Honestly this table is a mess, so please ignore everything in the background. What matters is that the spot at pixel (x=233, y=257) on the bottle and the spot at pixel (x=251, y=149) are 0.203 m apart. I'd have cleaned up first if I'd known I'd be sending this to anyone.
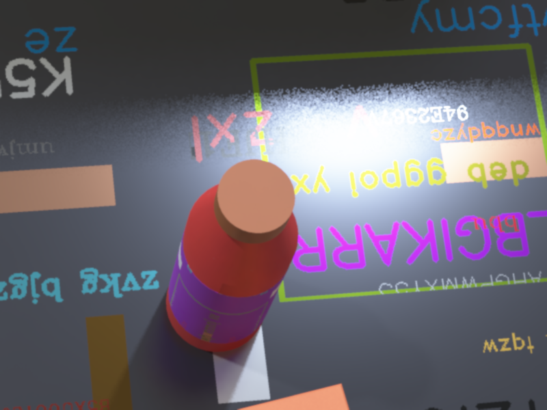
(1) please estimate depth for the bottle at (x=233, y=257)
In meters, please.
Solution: 0.95
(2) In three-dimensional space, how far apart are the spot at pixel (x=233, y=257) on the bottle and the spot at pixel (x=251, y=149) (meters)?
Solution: 0.203
